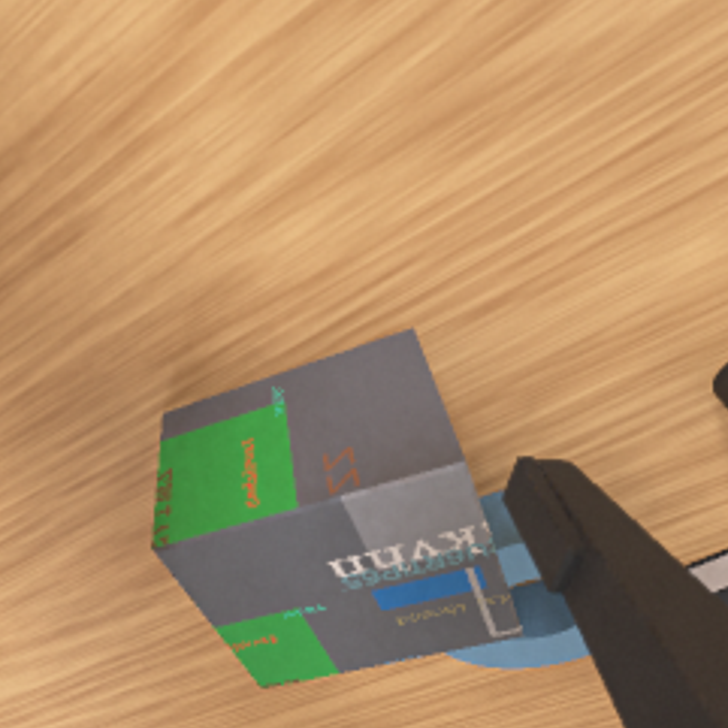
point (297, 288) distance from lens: 17.1cm.
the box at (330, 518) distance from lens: 15.1cm.
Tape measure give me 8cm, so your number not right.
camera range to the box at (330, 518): 8cm.
